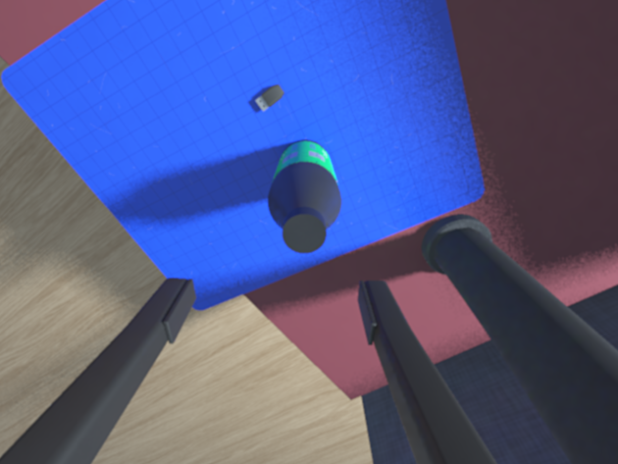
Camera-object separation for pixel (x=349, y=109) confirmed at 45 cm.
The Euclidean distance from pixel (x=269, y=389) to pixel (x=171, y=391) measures 78 cm.
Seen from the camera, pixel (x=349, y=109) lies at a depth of 45 cm.
